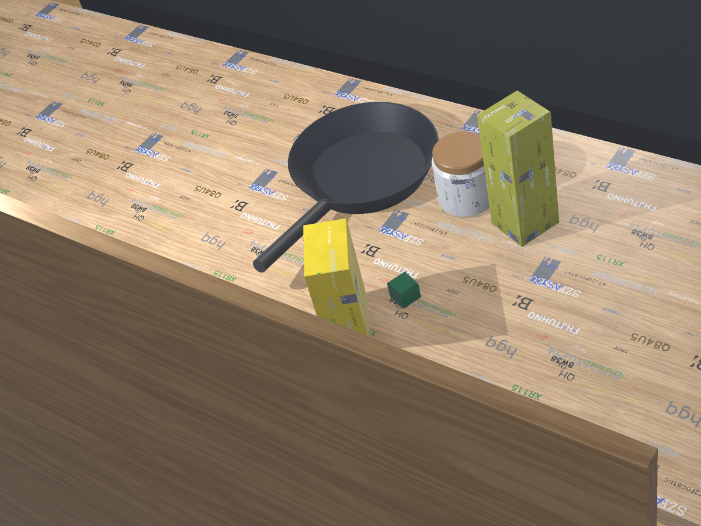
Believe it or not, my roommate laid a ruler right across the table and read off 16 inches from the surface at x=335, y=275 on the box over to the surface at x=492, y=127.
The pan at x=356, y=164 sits 100 inches from the camera.
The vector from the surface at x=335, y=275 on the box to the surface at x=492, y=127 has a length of 16 inches.
